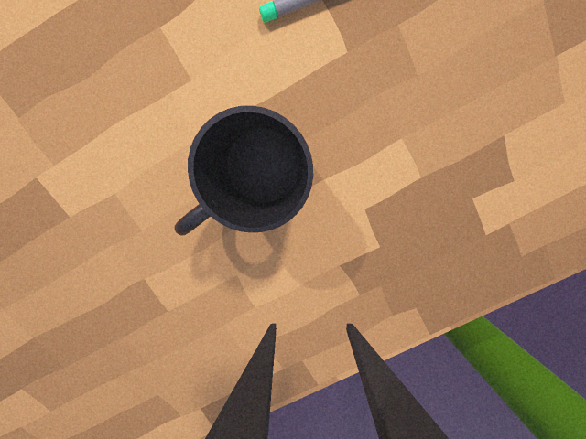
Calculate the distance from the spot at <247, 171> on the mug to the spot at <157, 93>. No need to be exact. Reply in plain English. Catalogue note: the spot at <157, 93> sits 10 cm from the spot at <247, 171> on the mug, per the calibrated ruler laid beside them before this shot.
Going straight from the spot at <247, 171> on the mug to the spot at <157, 93> covers 10 cm.

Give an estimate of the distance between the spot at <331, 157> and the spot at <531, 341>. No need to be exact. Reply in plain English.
As the crow flies, the spot at <331, 157> to the spot at <531, 341> is 214 cm.

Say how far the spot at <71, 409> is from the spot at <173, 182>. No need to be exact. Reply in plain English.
Measured point to point, the spot at <71, 409> and the spot at <173, 182> are 32 cm apart.

